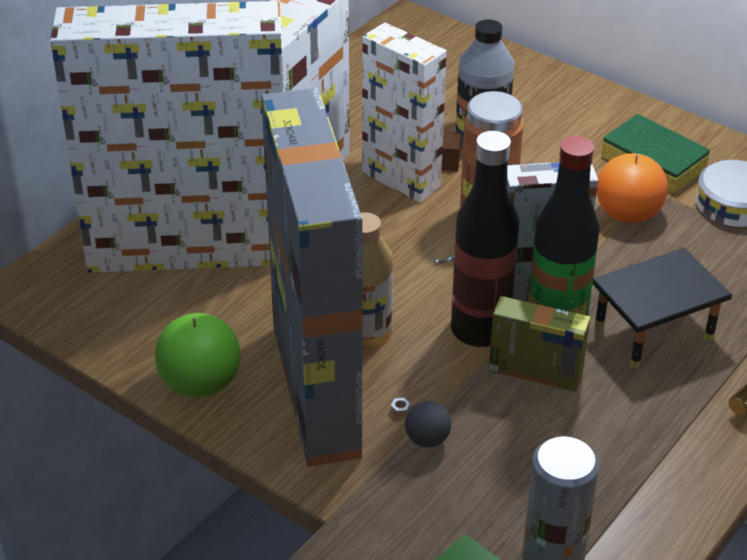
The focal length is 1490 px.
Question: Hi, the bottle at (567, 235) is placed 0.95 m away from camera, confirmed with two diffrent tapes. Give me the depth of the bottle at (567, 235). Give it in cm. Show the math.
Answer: Distance ≈ 95.0 cm (given)
No estimate is needed, so the answer is 95.0 cm.
